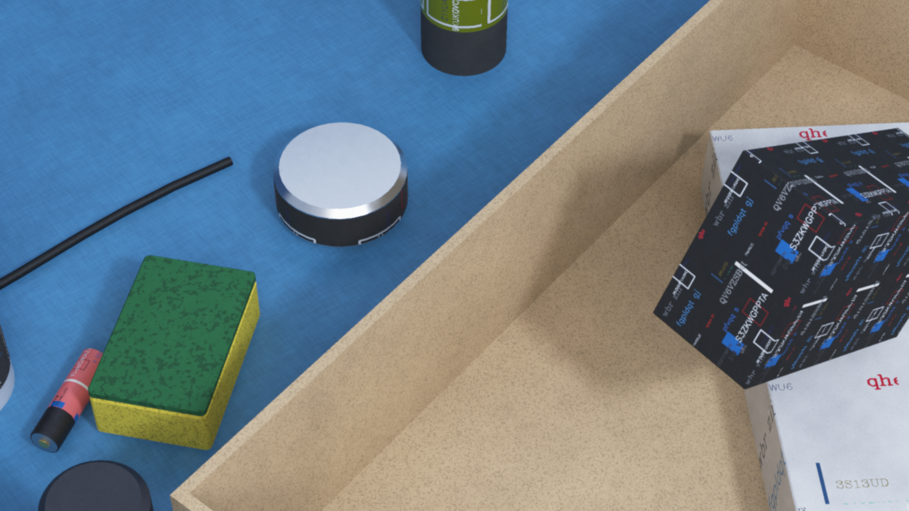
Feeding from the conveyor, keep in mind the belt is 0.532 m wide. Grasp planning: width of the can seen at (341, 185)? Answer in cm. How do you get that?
Distance ~ 112.0 cm
Edges: (274, 185), (407, 185)
Span in the image = 407 - 274 = 133 px
Focal length ~ 1790 px
Actual span = distance * span in the image / focal length = 112.0 * 133 / 1790 = 8.3 cm
